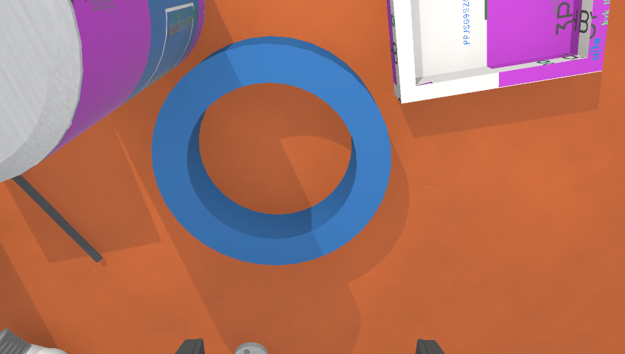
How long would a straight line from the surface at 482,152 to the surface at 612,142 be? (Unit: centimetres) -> around 6.5 cm
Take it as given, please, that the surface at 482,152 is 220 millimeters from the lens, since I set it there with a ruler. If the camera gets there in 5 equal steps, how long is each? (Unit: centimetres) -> 4.4 cm
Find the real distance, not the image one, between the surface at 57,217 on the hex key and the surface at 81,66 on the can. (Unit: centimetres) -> around 17.4 cm
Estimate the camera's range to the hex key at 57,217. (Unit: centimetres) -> around 22.8 cm
